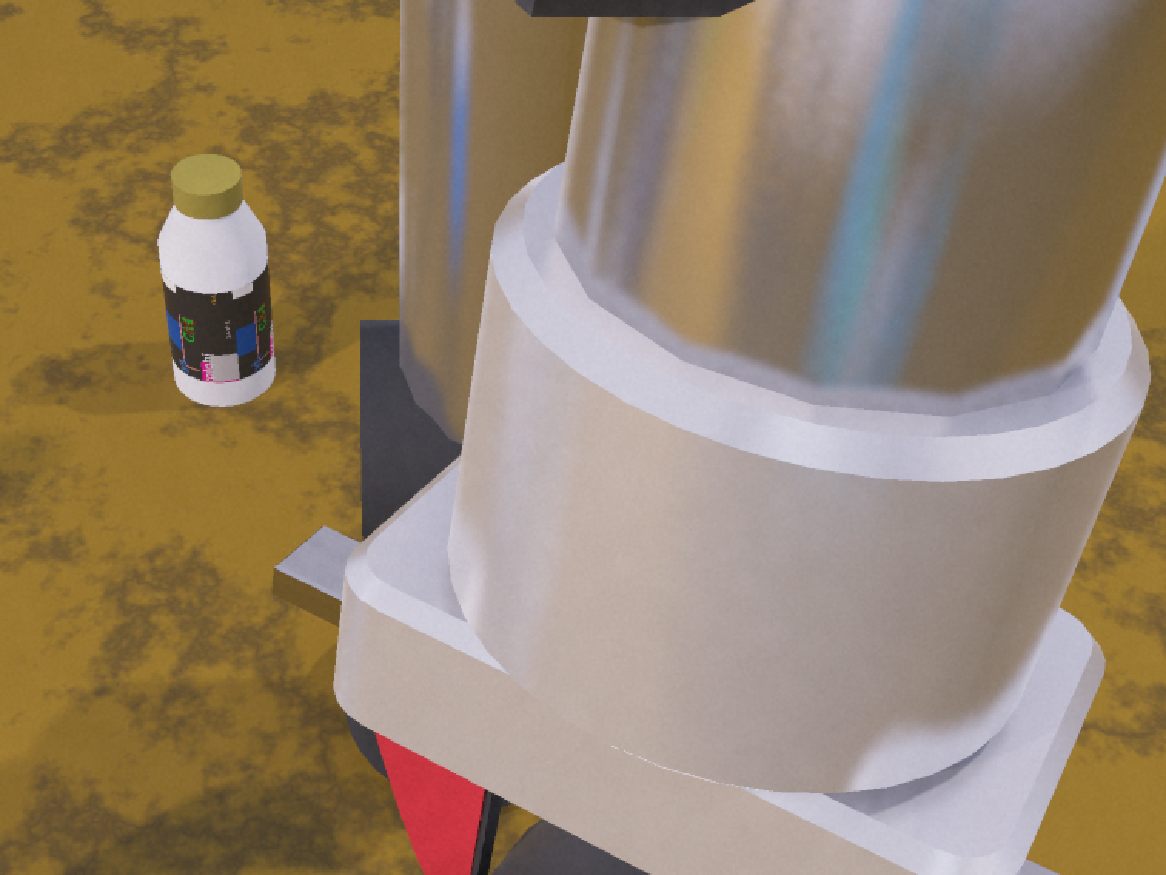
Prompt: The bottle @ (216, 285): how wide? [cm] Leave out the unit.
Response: 4.6

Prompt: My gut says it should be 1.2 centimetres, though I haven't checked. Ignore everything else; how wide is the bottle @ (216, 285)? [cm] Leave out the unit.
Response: 4.6

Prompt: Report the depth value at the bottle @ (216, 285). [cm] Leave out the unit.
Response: 74.5

